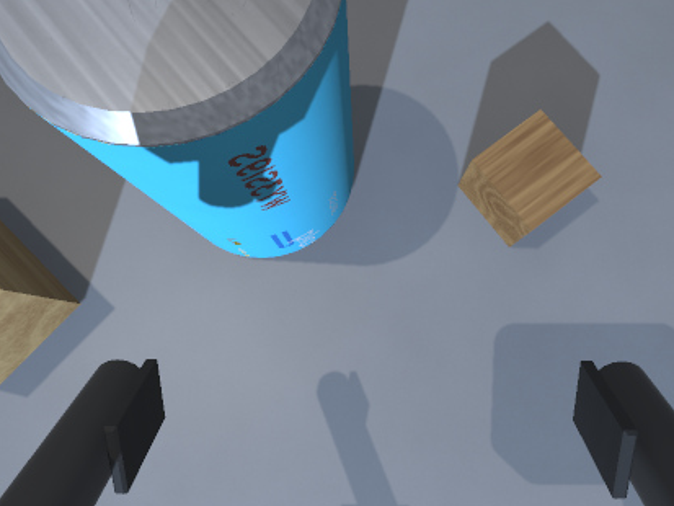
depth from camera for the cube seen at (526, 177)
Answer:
7.1 in.
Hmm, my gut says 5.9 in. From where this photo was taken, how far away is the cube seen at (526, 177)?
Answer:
7.1 in.
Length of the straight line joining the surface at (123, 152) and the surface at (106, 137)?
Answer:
0.2 in.
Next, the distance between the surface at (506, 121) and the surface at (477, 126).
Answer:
0.5 in.
